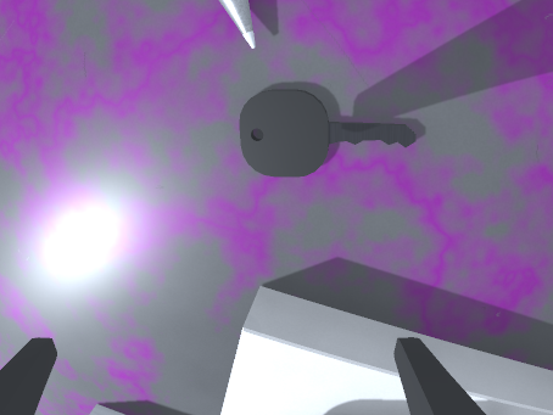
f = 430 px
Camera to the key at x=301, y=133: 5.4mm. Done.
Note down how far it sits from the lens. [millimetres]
5.4mm can't be right. It looks like about 129mm.
